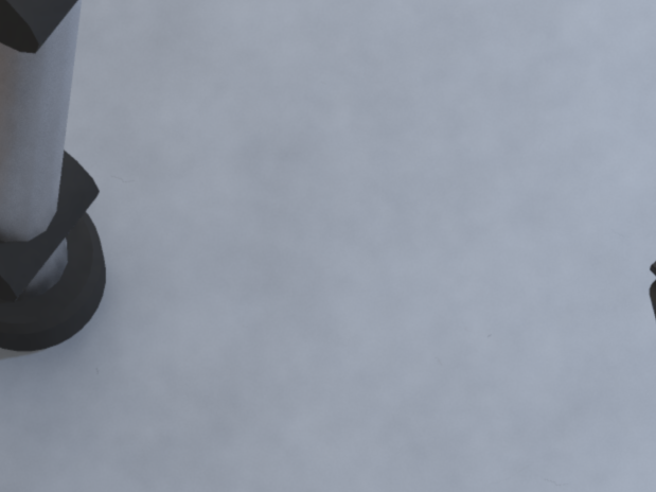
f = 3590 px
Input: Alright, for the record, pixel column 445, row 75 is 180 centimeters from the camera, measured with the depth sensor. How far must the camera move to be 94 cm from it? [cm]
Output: 86 cm.
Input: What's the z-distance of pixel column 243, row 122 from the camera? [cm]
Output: Roughly 179 cm.
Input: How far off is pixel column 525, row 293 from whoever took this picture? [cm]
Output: Roughly 176 cm.
